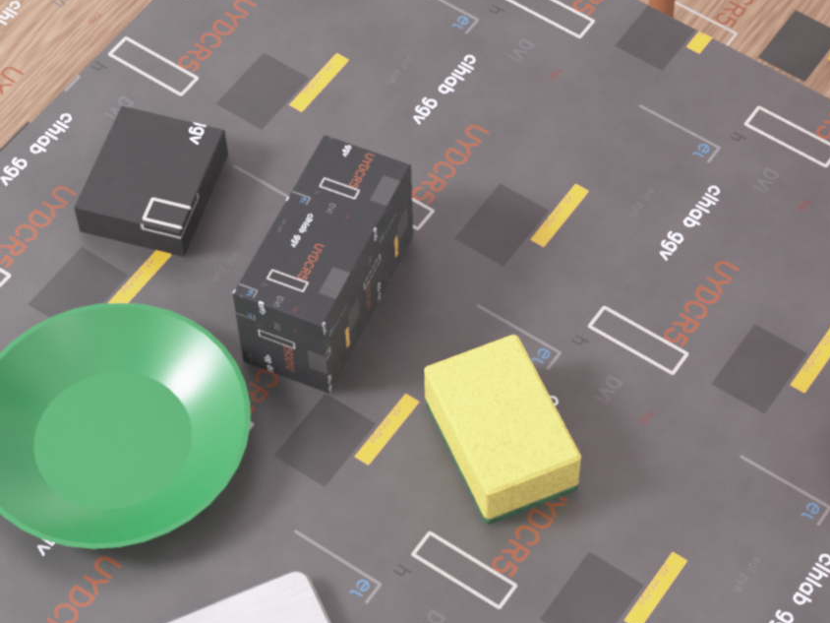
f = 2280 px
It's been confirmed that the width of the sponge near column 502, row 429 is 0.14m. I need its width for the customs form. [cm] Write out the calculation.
Actual size ≈ 14.0 cm (your figure)
No estimate is needed, so the answer is 14.0 cm.
